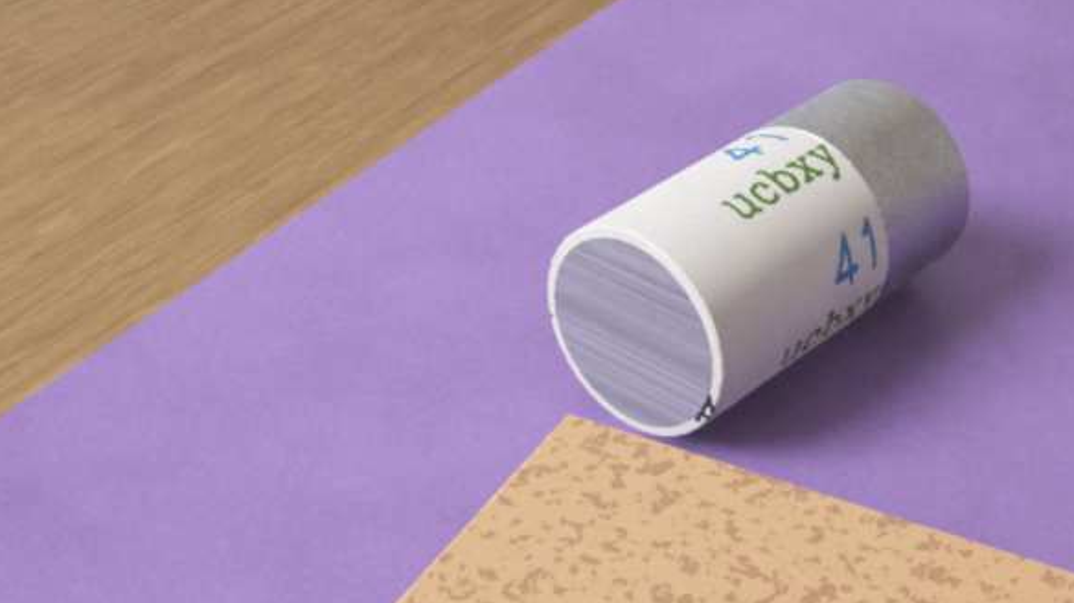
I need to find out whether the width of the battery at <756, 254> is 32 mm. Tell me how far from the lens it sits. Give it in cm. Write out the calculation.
Real span ≈ 2.5 cm
Opposite edges: (705, 158), (817, 344)
Span in the image = √((817 − 705)² + (344 − 158)²) = 217 px
Focal length ≈ 1860 px
Depth = focal length × real span ÷ span in the image = 1860 × 2.5 ÷ 217 = 21.4 cm
